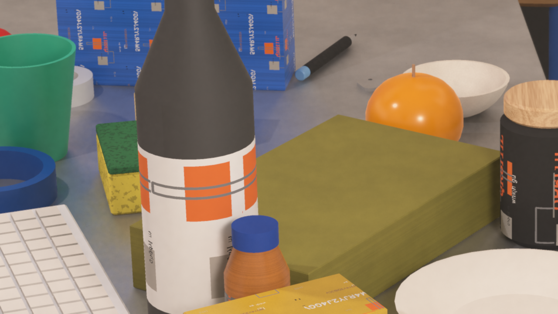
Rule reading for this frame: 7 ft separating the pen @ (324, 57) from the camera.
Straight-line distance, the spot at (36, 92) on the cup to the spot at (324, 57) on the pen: 1 ft.
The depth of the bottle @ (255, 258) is 5 ft.
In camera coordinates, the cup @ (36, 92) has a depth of 6 ft.
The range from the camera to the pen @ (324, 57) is 7 ft.
